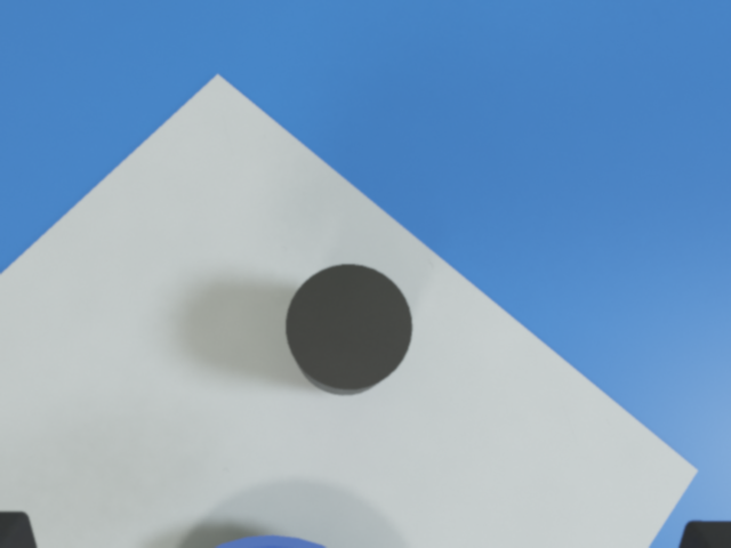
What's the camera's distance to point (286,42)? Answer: About 245 millimetres.
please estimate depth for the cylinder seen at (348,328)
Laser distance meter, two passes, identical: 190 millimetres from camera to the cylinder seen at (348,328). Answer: 190 millimetres.
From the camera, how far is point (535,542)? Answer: About 221 millimetres.
